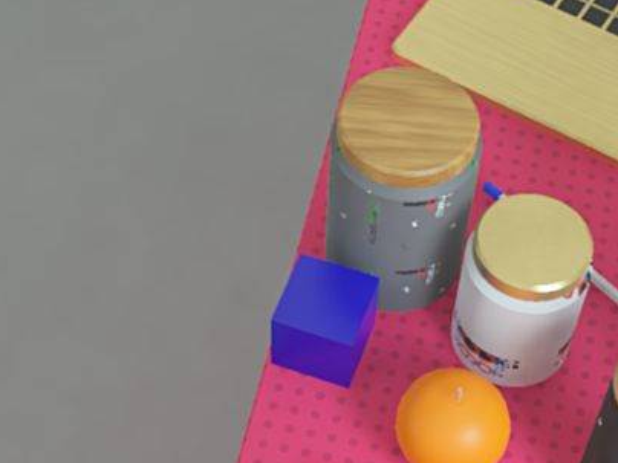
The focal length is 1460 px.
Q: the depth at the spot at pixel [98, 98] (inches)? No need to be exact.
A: approximately 73 inches
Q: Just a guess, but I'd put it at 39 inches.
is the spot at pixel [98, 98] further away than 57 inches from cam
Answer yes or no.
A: yes
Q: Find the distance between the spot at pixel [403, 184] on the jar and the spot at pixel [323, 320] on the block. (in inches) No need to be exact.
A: approximately 4 inches
